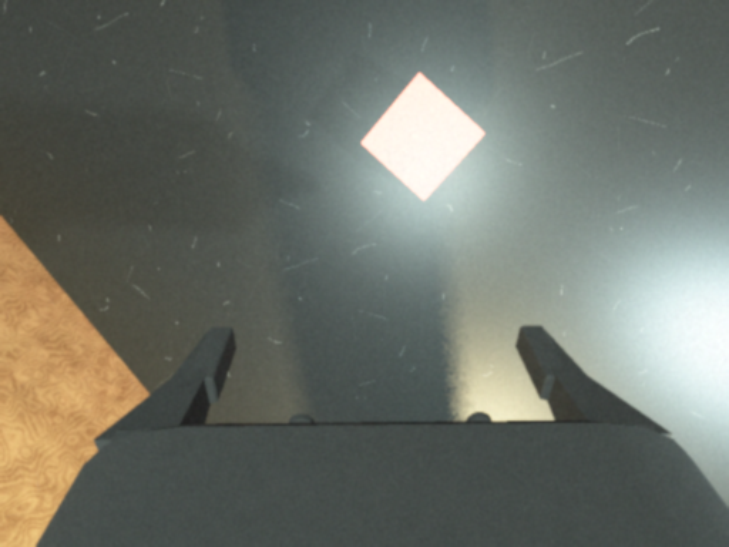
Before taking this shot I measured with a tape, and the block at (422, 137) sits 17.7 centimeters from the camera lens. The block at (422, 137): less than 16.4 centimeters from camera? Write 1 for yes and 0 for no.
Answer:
0
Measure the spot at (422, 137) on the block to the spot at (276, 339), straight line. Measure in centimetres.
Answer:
Approximately 13.1 centimeters
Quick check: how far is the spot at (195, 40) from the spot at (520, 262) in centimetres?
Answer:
Approximately 19 centimeters
